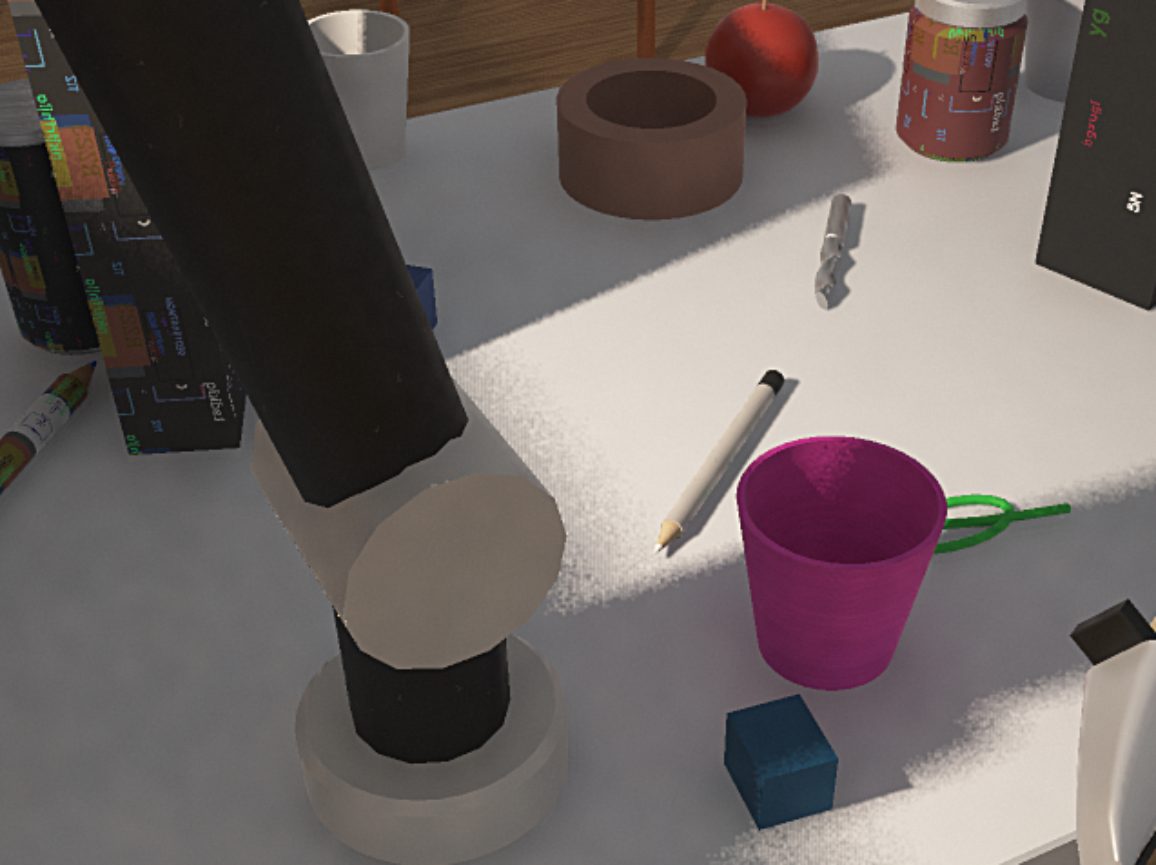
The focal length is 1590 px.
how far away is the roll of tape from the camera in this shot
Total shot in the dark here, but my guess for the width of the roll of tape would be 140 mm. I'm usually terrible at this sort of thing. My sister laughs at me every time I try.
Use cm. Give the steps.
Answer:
True size: about 10.5 cm
Edges: (558, 138), (743, 138)
Apparent size = 743 - 558 = 185 px
Depth = focal length * true size / apparent size = 1590 * 10.5 / 185 = 90.2 cm
